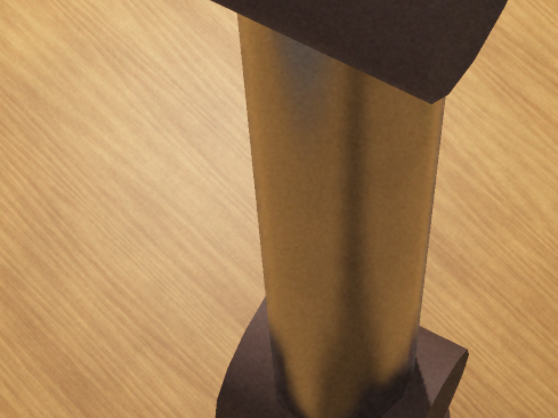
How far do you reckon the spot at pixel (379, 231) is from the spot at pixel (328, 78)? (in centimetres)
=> Approximately 11cm.
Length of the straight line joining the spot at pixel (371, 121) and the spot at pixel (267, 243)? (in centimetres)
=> Approximately 13cm.
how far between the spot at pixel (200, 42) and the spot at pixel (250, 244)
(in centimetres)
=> Approximately 12.5cm.
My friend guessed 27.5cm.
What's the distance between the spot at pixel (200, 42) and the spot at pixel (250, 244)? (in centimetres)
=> Approximately 12.5cm.
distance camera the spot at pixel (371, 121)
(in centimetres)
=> Approximately 51.2cm.
